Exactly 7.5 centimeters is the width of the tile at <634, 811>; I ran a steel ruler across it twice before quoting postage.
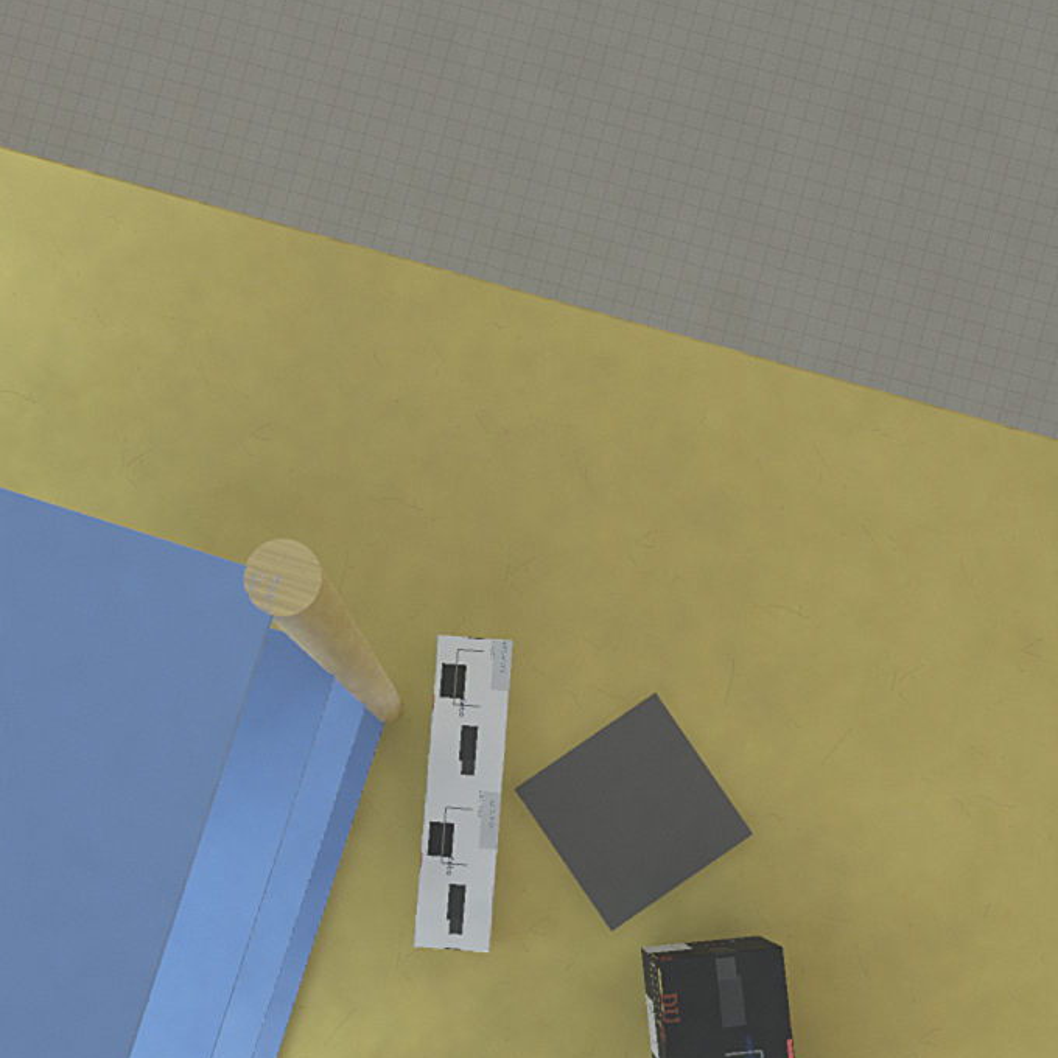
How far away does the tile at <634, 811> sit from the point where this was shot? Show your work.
Physical size ≈ 7.5 cm (as stated)
Opposite edges: (563, 859), (703, 763)
Size in the image = sqrt((703 - 563)^2 + (859 - 763)^2) = 170 px
Focal length ≈ 1890 px
Depth = focal length * physical size / size in the image = 1890 * 7.5 / 170 = 83.4 cm
